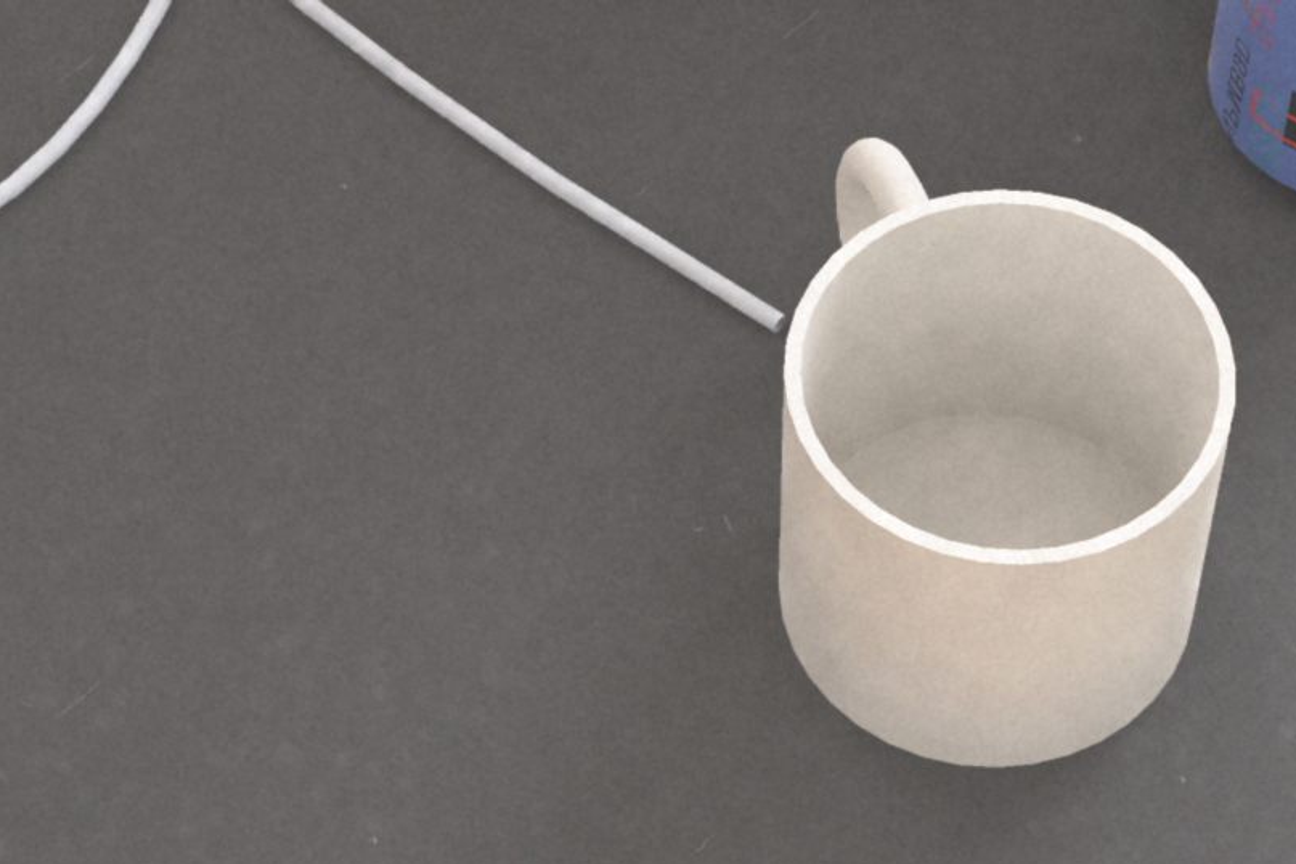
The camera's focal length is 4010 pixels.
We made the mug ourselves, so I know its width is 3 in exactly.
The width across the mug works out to 3 in.
